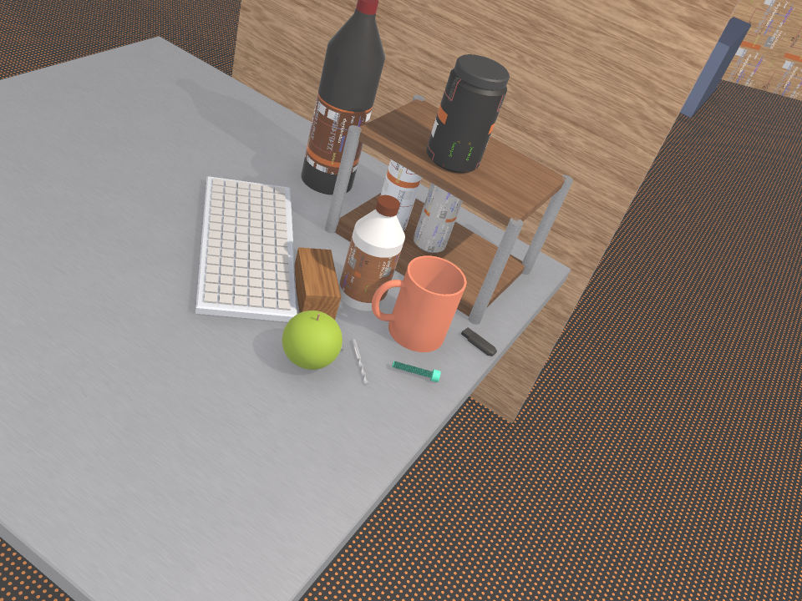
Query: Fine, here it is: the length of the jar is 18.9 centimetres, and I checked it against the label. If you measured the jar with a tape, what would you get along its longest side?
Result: 18.9 centimetres
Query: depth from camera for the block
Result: 129.2 centimetres
